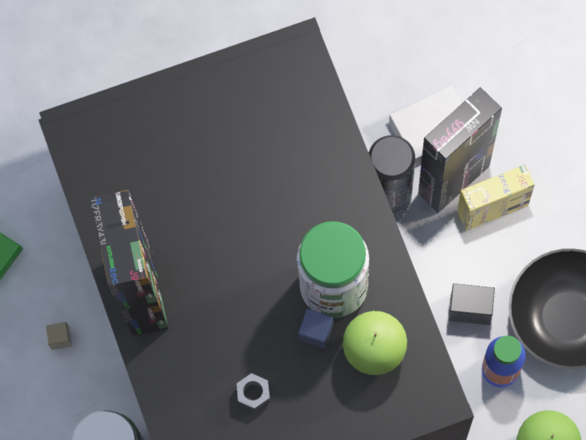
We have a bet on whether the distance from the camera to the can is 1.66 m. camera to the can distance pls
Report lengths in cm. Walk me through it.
Actual size ≈ 4.1 cm
Edges: (380, 179), (414, 166)
Apparent size = √((414 - 380)² + (179 - 166)²) = 36 px
Focal length ≈ 1730 px
Distance from the camera = focal length × actual size / apparent size = 1730 × 4.1 / 36 = 197.0 cm
